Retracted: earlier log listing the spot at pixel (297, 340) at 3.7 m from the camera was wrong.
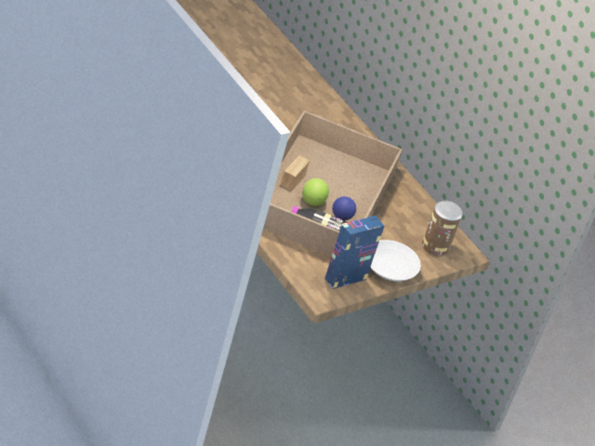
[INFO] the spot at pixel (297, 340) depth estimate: 4.68 m
